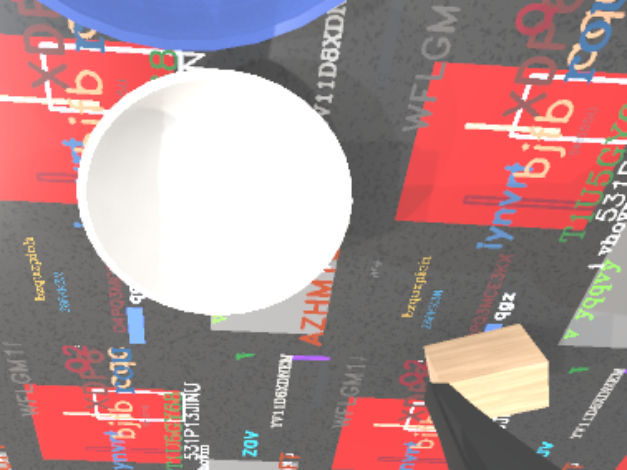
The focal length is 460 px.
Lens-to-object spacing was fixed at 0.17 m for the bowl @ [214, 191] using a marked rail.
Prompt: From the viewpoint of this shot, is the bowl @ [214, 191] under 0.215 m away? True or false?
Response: True.

